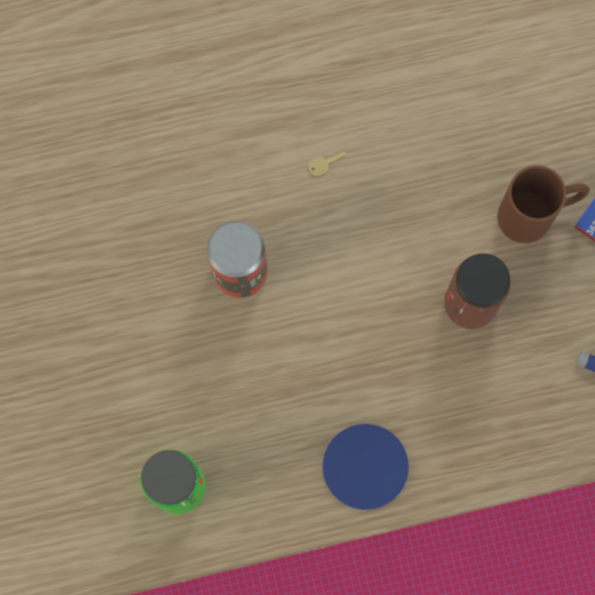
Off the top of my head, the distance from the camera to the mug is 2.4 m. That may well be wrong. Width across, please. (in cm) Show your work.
Distance from the camera ≈ 176.4 cm
Edge pixels: (502, 230), (560, 176)
Span in pixels = √((560 − 502)² + (230 − 176)²) = 79 px
Focal length ≈ 1500 px
True span = distance from the camera × span in pixels / focal length = 176.4 × 79 / 1500 = 9.3 cm
